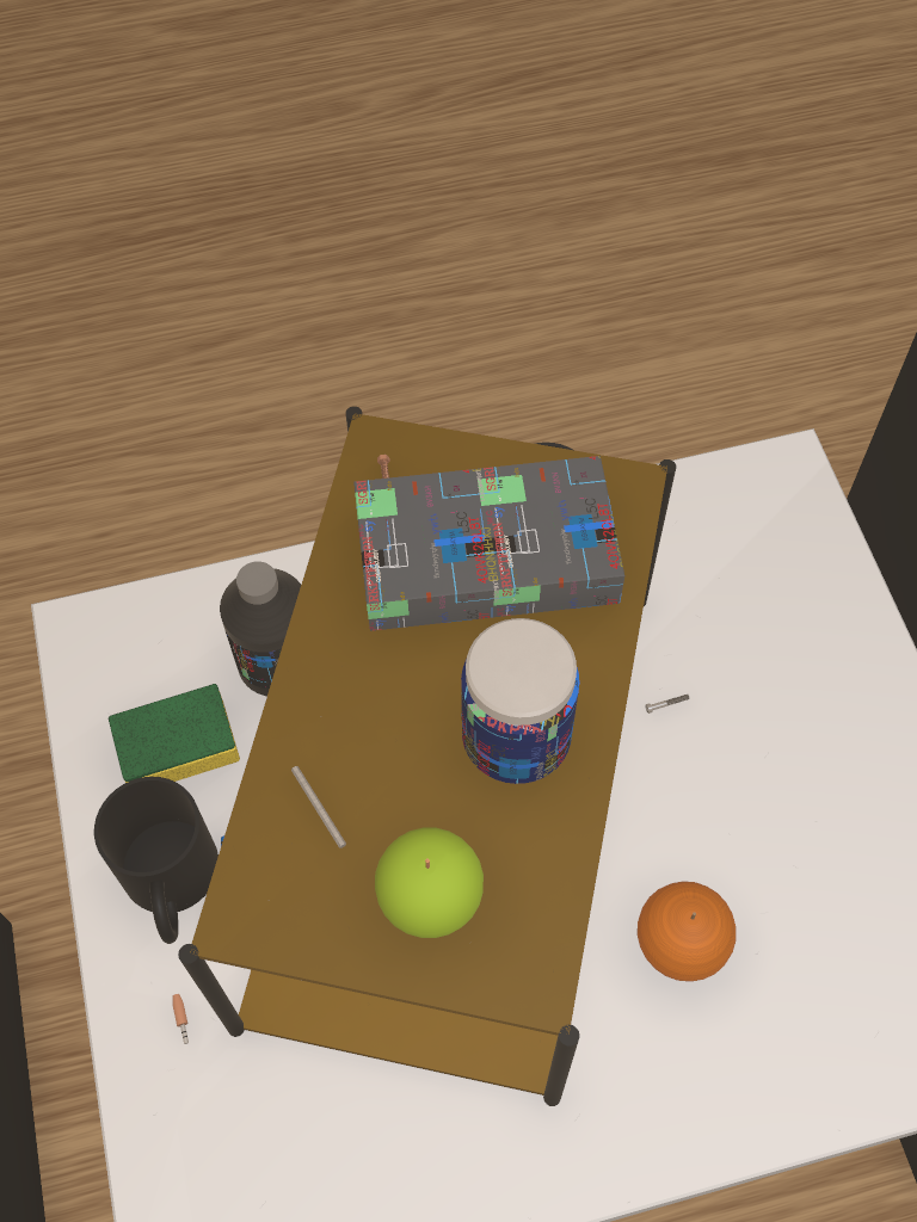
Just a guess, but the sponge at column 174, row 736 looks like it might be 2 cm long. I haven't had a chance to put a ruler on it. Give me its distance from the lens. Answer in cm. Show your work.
Real span ≈ 8.9 cm
Endpoints: (117, 756), (228, 722)
Span in the image = sqrt((228 - 117)^2 + (756 - 722)^2) = 116 px
Focal length ≈ 1430 px
Depth = focal length * real span / span in the image = 1430 * 8.9 / 116 = 109.7 cm
